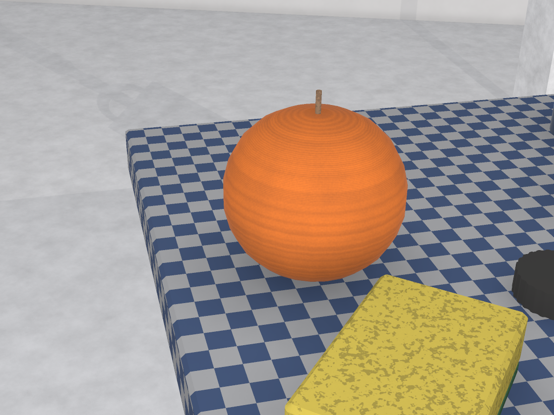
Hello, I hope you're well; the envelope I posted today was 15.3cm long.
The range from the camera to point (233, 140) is 51.5cm.
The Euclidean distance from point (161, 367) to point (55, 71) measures 164.2cm.
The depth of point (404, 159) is 49.5cm.
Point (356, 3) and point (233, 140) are 303.2cm apart.
